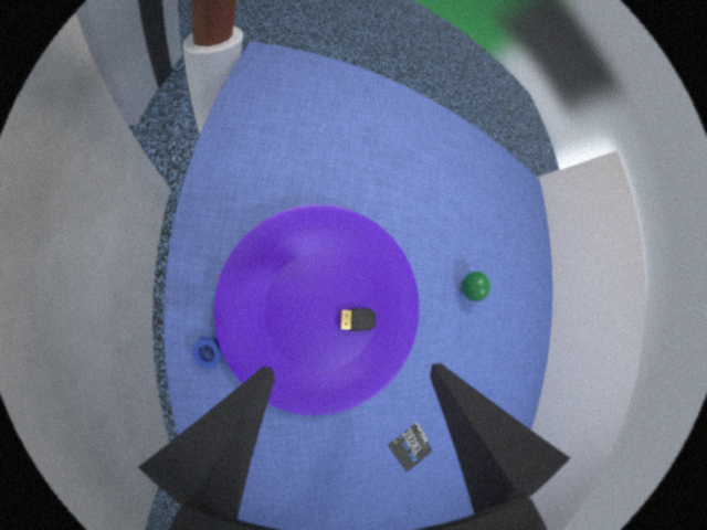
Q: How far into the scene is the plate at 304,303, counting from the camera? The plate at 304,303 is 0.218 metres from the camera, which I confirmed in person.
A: 0.218 metres
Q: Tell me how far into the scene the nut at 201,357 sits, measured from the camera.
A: approximately 0.169 metres
